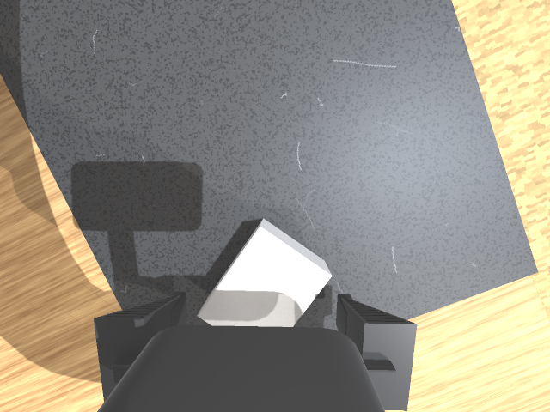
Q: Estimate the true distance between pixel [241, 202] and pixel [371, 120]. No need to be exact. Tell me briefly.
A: It's about 0.09 meters.
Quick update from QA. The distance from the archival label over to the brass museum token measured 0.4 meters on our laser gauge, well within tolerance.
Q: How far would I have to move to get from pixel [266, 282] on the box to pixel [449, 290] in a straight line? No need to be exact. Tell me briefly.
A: They're about 0.12 meters apart.
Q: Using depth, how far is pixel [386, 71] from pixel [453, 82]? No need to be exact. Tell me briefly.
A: It comes to 0.04 meters.
